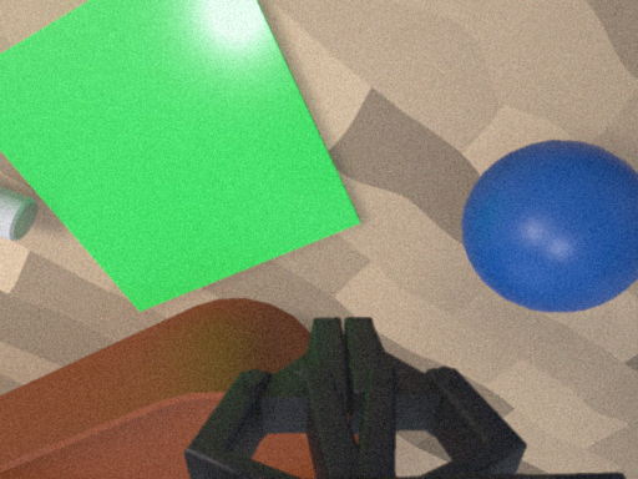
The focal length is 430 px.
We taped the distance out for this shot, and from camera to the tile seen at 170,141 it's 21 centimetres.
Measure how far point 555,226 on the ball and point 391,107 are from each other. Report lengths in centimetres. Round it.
It comes to 9 centimetres.
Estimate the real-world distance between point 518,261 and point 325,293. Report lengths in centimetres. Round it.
It comes to 12 centimetres.
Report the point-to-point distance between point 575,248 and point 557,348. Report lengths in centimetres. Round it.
It comes to 16 centimetres.
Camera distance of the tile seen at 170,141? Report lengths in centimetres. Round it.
21 centimetres, going by the figure you gave.
